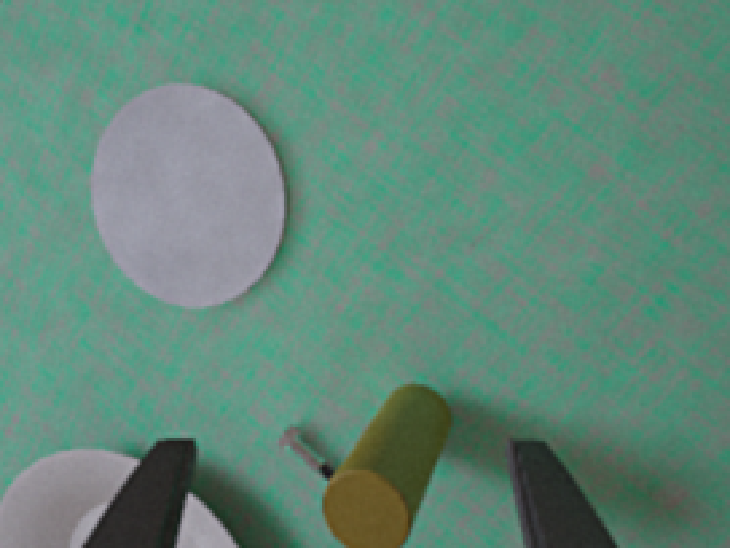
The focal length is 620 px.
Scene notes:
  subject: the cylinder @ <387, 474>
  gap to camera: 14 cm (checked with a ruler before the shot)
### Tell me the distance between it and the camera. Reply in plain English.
The camera is 14 cm from the cylinder @ <387, 474>.

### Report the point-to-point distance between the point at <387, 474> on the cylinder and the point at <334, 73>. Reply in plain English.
10.9 cm

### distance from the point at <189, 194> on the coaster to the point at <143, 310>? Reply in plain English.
4.7 cm

